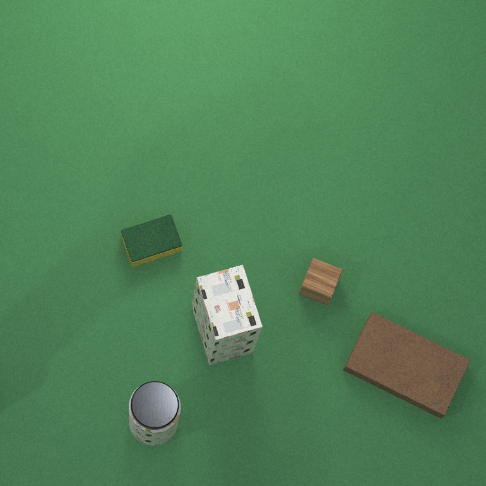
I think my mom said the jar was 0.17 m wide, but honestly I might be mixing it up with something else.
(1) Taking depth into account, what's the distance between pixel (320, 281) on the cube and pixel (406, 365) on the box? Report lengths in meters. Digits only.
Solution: 0.19
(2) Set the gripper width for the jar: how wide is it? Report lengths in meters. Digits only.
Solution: 0.07
